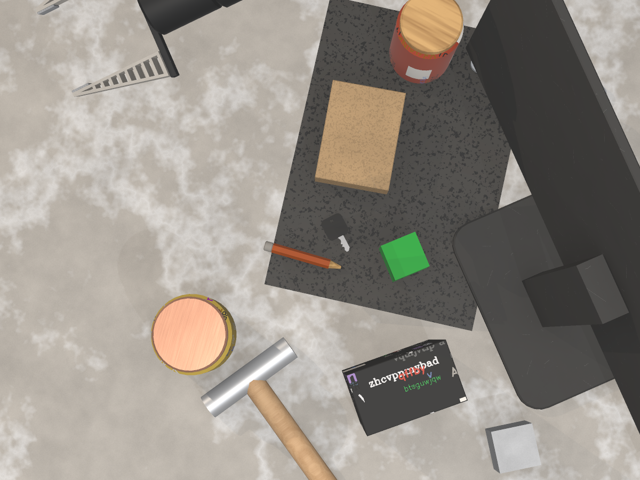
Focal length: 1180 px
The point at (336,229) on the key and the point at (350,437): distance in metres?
0.228

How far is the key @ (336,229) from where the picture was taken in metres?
1.298

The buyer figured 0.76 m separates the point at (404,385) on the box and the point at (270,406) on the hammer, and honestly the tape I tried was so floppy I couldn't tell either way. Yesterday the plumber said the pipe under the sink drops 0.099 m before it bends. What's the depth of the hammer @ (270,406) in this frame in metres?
1.26

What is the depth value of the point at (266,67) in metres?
1.317

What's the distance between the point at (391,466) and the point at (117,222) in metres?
0.403

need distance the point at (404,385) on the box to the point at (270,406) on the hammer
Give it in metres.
0.198

